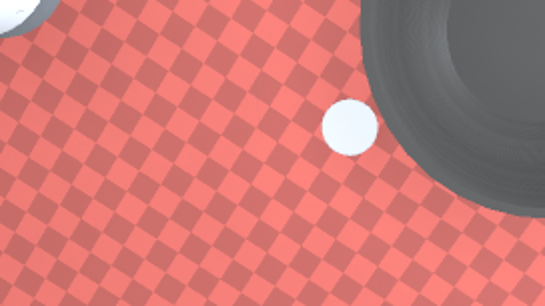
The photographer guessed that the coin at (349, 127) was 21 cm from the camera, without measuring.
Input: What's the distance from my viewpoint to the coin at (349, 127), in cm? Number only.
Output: 28.1
